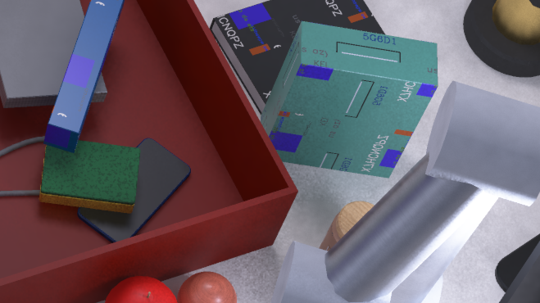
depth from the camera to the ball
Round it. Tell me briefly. Close to 2.5 m.
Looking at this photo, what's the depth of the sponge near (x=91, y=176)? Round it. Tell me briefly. About 2.6 m from the camera.
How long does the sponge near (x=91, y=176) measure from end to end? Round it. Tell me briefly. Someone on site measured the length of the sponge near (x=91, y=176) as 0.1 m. 0.1 m end to end.
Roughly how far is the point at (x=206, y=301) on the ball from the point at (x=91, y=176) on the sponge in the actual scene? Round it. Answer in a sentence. I get 0.2 m.
